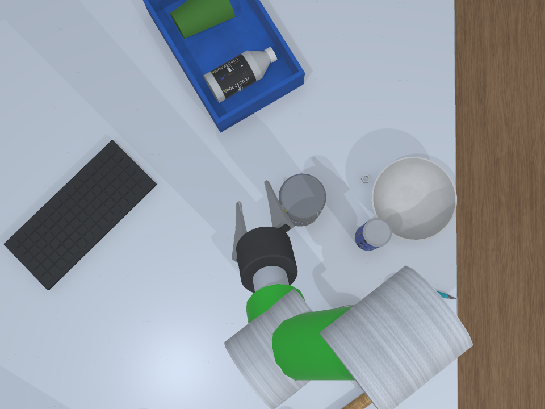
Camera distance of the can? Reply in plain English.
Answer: Its depth is about 121 cm.
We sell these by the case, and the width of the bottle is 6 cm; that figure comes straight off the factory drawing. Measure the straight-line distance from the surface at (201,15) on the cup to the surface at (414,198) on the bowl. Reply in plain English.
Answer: It comes to 55 cm.
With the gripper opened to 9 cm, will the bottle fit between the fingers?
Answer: yep
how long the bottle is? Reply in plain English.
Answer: It's 15 cm long.
